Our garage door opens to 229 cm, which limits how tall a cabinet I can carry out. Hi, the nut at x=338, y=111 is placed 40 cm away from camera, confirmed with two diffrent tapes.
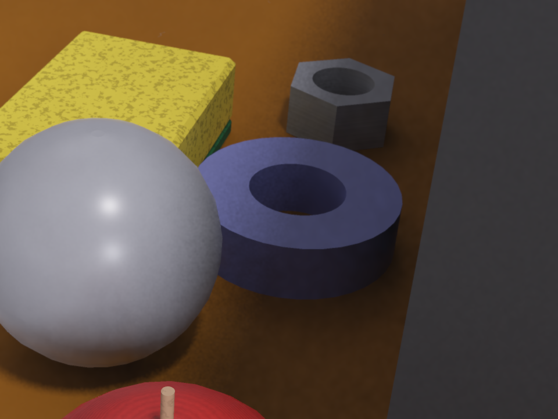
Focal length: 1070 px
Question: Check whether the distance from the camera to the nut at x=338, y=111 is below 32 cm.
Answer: no

